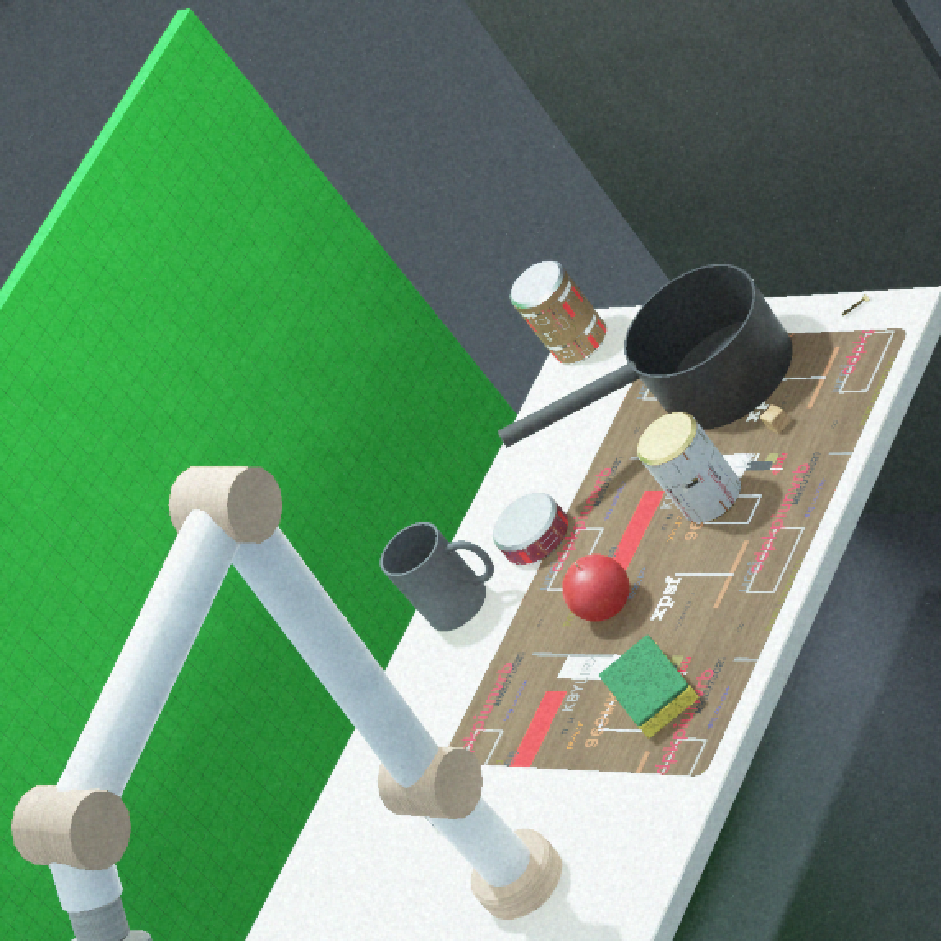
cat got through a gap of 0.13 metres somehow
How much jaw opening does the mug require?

0.12 metres.

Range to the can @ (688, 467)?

3.61 metres.

